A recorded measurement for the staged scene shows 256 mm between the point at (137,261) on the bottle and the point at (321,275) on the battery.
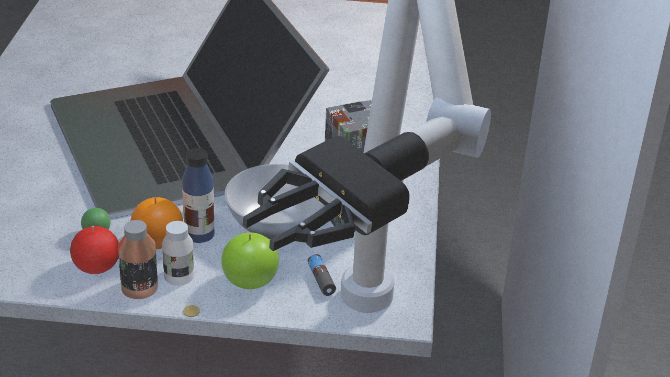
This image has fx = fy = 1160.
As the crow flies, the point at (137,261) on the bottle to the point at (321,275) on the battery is 256 mm.
